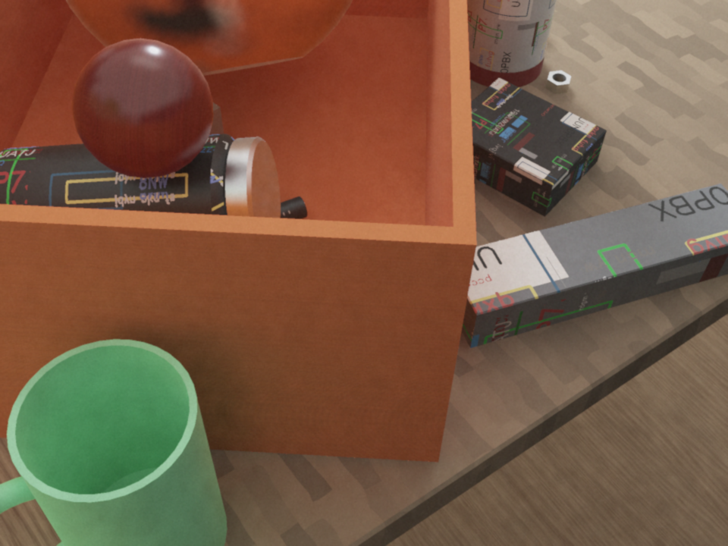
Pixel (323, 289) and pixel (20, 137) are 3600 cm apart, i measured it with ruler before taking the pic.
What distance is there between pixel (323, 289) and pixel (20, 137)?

I think there's been a mix-up: it looks like 35.2 cm, not 3600 cm.

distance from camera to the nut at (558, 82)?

64.4 cm

